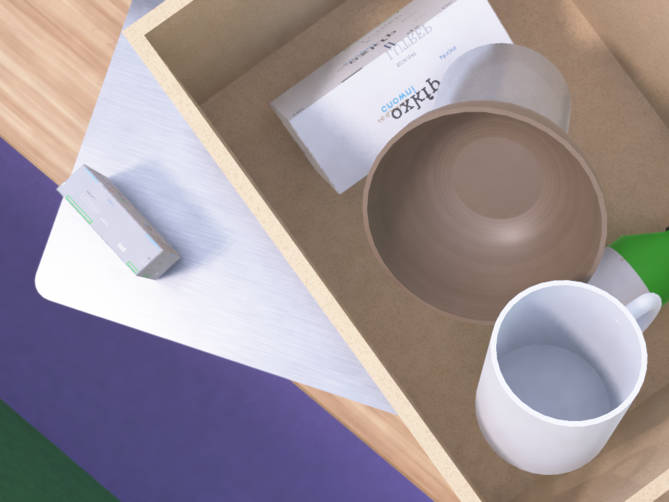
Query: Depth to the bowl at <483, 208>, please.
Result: 29.9 inches.
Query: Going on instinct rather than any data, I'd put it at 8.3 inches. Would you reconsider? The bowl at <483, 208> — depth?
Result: 29.9 inches.
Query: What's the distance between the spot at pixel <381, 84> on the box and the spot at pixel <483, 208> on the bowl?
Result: 4.6 inches.
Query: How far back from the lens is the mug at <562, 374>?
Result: 29.3 inches.
